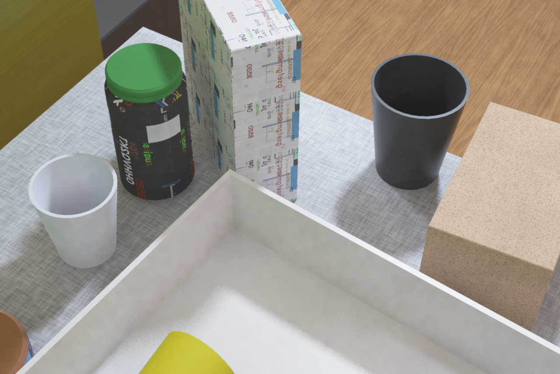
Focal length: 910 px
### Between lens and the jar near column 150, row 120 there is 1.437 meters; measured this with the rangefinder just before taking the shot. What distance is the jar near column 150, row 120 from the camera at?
1.437 meters

